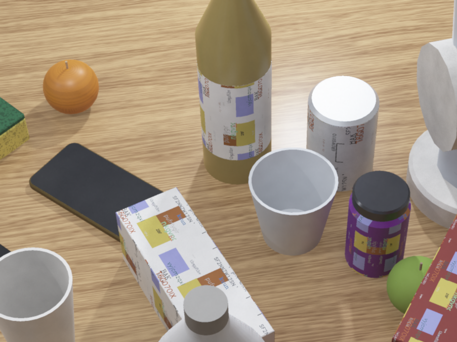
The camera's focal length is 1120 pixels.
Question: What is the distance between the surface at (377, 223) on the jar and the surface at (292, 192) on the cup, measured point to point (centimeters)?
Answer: 13.8 centimeters

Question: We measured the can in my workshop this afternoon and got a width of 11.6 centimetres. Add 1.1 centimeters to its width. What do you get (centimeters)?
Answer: 12.7 centimeters

